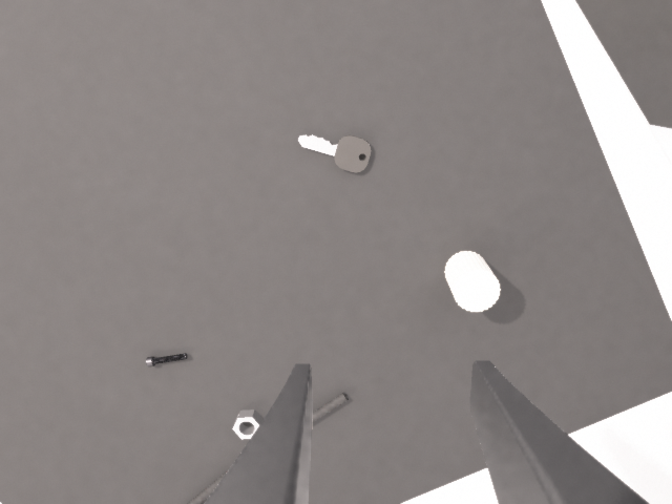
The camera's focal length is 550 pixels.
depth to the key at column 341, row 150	296 mm
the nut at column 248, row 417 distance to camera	346 mm
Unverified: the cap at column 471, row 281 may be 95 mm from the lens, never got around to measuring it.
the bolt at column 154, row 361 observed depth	340 mm
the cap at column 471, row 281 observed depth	288 mm
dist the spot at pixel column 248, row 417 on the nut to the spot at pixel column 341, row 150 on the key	177 mm
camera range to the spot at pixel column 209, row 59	287 mm
